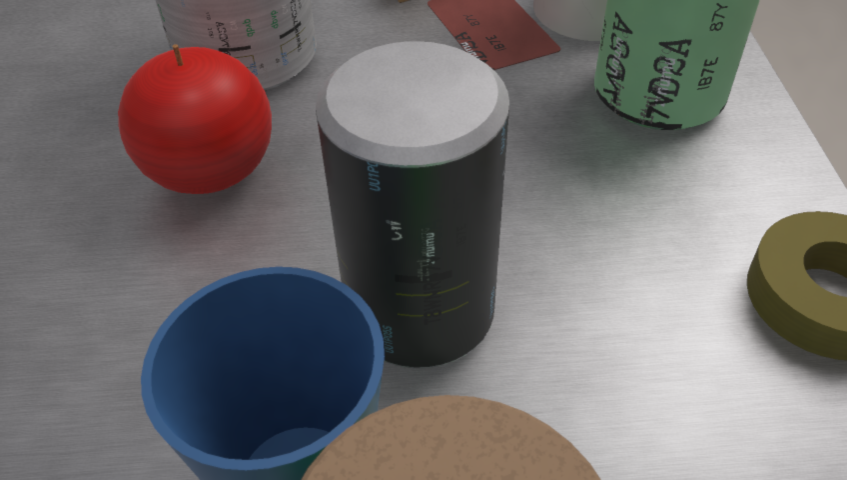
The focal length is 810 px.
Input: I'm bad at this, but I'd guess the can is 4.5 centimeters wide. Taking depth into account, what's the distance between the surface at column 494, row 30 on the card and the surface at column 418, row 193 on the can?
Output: 27.8 centimeters
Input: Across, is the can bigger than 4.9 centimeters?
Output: yep
